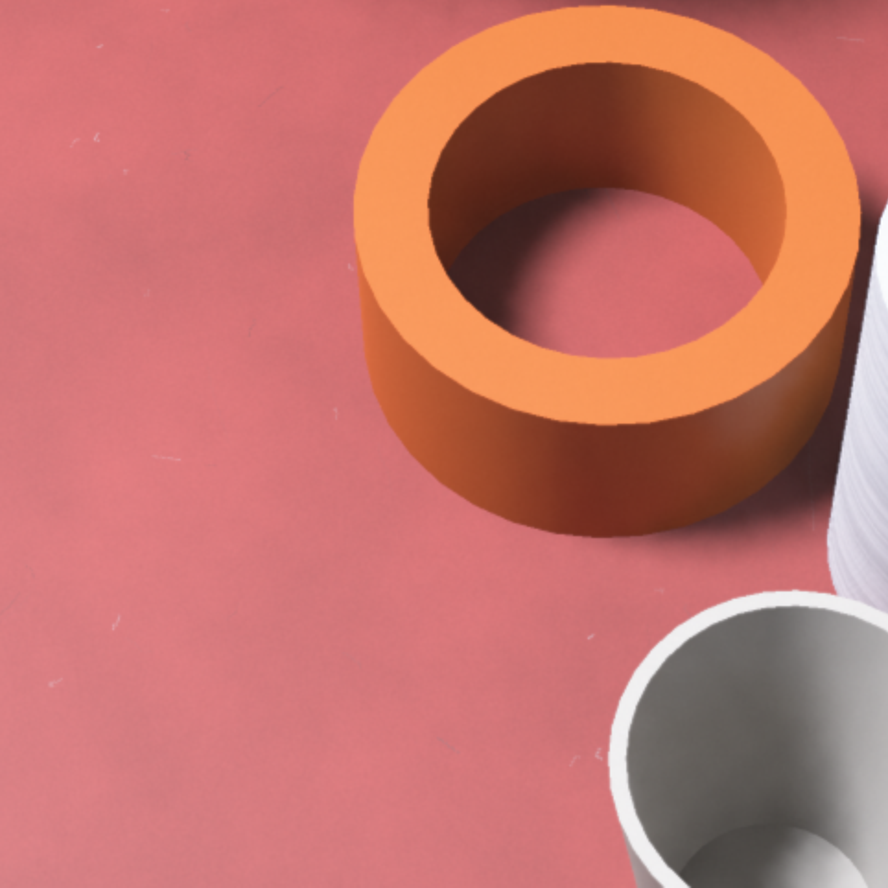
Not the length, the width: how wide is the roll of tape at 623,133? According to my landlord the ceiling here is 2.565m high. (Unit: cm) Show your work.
Depth ≈ 63.9 cm
Edge pixels: (358, 271), (853, 271)
Size in pixels = 853 - 358 = 495 px
Focal length ≈ 3070 px
Real size = depth · size in pixels / focal length = 63.9 · 495 / 3070 = 10.3 cm
